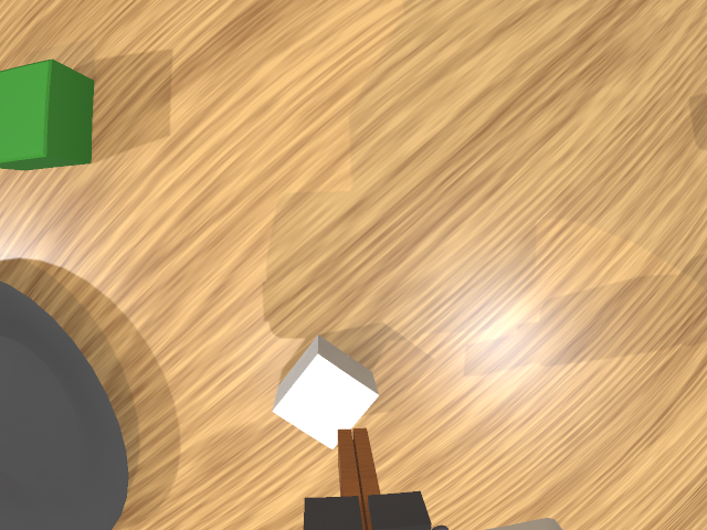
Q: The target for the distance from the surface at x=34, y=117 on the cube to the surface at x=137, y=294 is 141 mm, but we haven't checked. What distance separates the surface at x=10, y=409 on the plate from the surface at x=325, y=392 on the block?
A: 199 mm
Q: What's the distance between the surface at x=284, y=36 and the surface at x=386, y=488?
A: 247 mm
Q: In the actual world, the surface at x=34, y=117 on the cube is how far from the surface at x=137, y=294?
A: 102 mm
